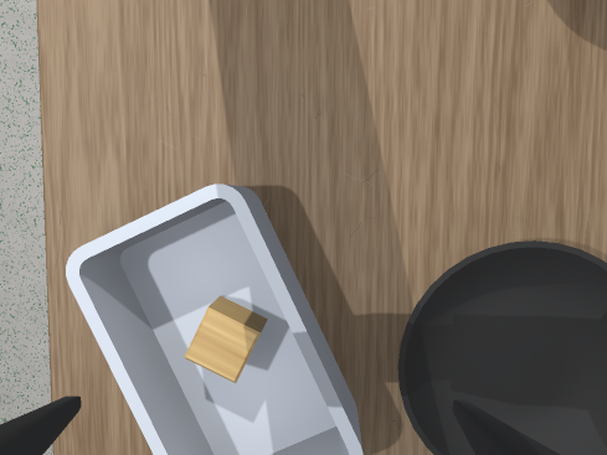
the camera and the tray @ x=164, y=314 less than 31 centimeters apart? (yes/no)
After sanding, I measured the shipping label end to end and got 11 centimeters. yes
